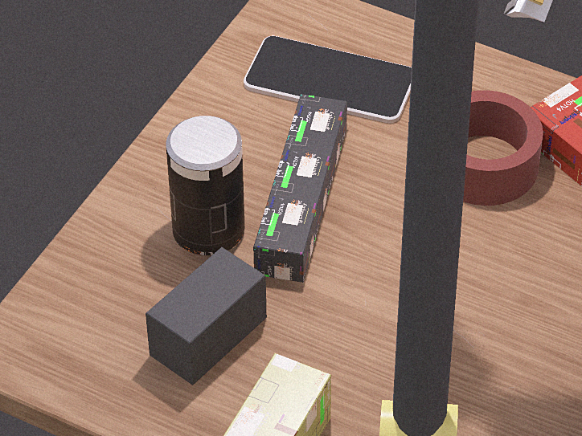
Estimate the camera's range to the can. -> ~1.7 m
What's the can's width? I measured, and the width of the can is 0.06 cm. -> 0.06 cm can't be right. It looks like about 0.06 m.
